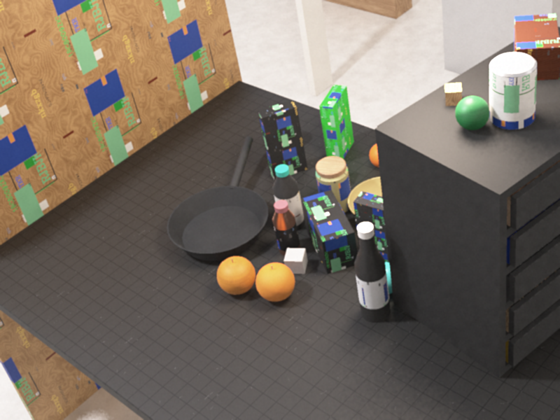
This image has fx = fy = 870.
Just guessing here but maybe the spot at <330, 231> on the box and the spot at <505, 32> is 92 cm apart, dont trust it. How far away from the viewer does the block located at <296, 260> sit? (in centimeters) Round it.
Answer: 187 cm
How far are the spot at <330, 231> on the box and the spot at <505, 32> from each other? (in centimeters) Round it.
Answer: 180 cm
